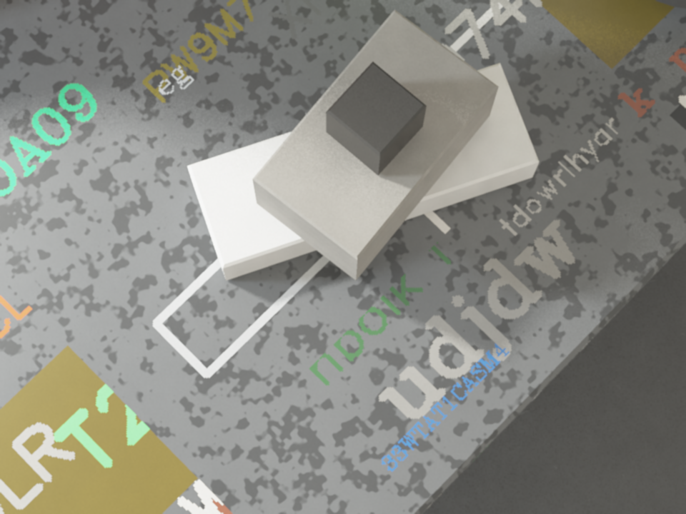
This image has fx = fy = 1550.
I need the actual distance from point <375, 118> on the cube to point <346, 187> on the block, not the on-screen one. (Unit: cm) 3.1 cm
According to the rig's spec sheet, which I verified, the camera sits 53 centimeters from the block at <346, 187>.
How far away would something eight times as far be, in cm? 424 cm
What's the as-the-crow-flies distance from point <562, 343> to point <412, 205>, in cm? 7.9 cm
